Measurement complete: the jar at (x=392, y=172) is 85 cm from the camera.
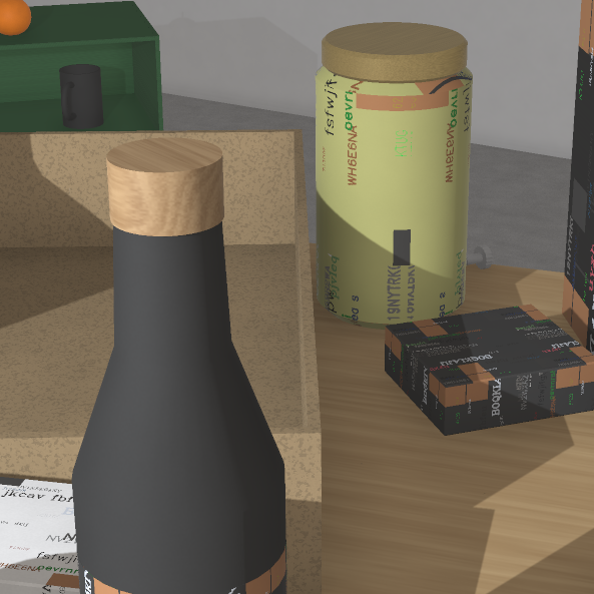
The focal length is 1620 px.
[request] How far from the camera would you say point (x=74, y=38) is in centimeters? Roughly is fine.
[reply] 263 cm
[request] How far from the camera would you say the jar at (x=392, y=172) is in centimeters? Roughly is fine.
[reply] 85 cm
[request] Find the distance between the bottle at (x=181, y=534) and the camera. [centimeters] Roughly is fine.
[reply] 43 cm
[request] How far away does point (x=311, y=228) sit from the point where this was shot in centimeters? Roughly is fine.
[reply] 375 cm
